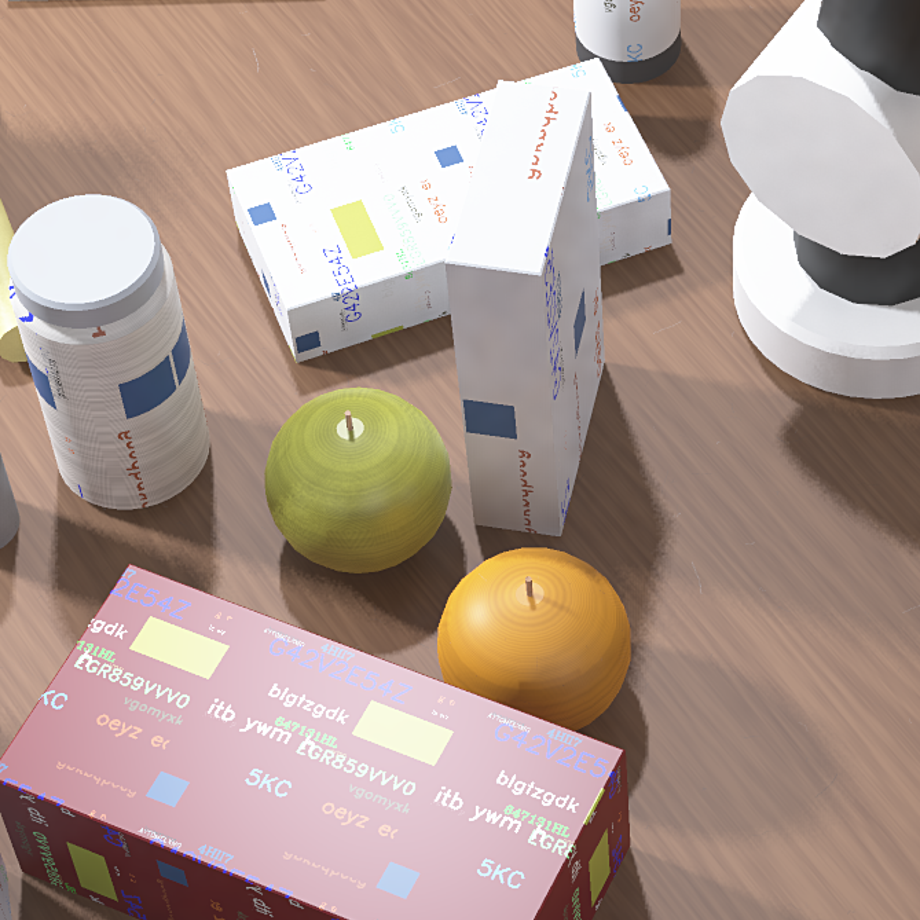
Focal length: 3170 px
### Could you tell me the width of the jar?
64 millimetres

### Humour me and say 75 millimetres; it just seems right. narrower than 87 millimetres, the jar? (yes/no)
Yes

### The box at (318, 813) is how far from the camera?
1168 millimetres

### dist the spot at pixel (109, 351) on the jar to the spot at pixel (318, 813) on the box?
213 millimetres

